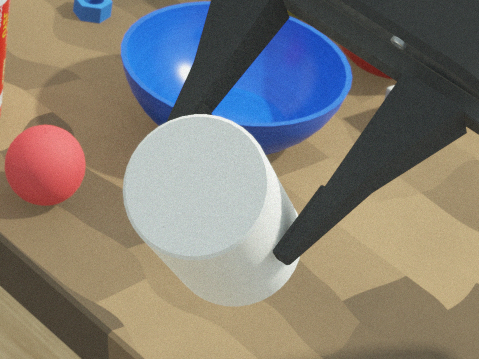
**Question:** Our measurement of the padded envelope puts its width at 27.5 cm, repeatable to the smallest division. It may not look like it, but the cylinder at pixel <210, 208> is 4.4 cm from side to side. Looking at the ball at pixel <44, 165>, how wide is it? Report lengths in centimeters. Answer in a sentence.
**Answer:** The width of the ball at pixel <44, 165> is 4.2 cm.

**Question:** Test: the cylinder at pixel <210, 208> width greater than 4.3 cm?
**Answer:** yes

